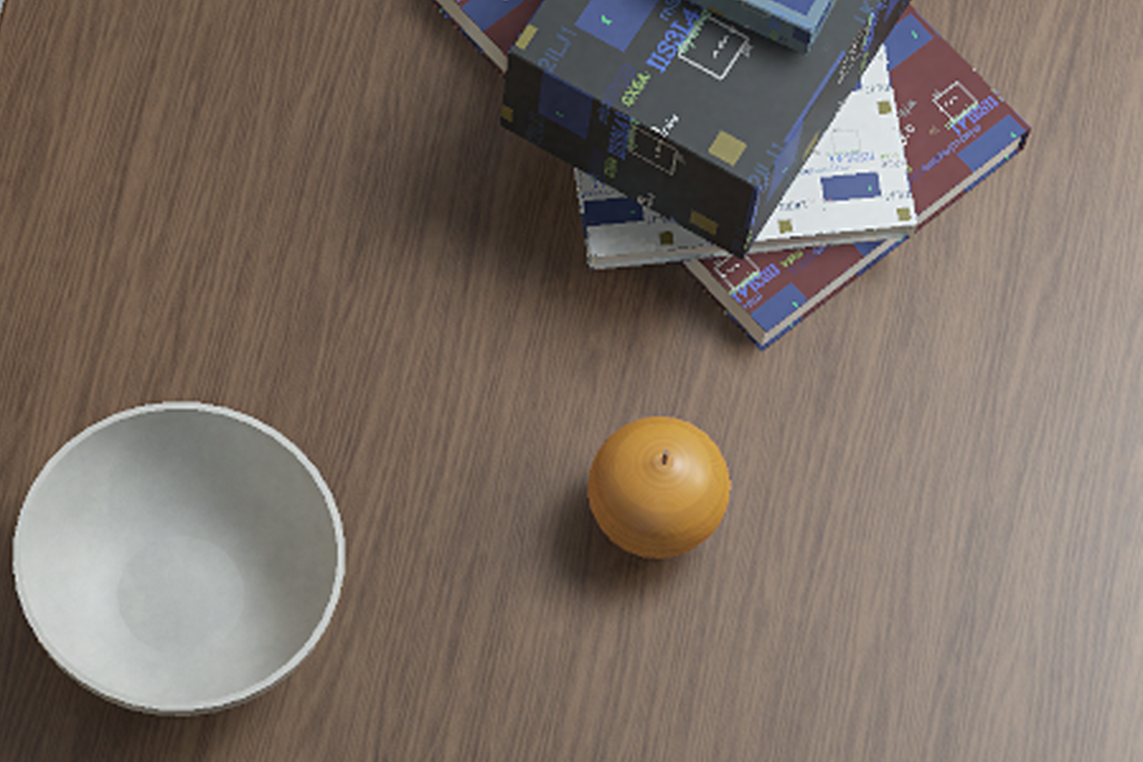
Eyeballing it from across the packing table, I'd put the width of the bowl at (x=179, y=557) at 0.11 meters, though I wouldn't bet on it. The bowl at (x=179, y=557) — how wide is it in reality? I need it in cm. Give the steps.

Depth ~ 191.1 cm
Endpoints: (34, 631), (325, 485)
Apparent size = sqrt((325 - 34)**2 + (631 - 485)**2) = 326 px
Focal length ~ 4560 px
Physical size = depth * apparent size / focal length = 191.1 * 326 / 4560 = 13.7 cm
